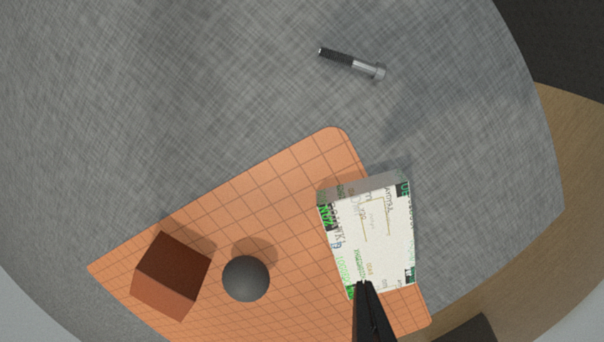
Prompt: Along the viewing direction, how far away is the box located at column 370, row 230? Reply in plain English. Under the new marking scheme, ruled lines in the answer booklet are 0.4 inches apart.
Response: Looks like 7.2 inches.

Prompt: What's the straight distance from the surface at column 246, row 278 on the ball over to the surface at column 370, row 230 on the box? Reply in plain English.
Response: Roughly 4.1 inches.

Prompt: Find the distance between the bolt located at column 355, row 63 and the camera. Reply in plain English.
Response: It's roughly 5.7 inches from the lens.

